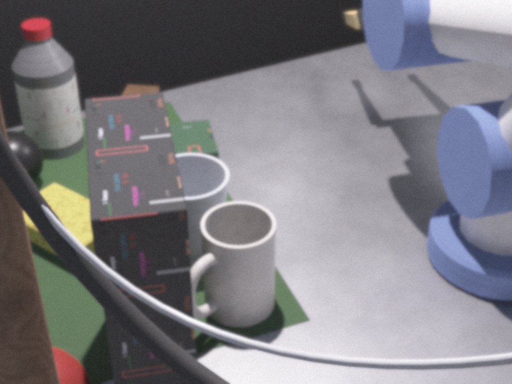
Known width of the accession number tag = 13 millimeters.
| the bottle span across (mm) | 66 |
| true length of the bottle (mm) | 164 |
